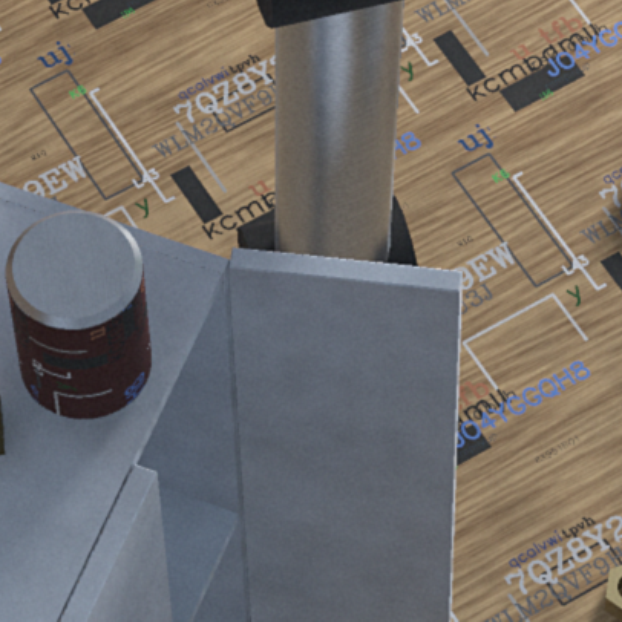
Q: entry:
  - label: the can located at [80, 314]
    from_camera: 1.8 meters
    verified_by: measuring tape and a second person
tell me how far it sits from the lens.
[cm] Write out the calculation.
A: Depth = 180.0 cm (your figure)
Answer: 180.0 cm
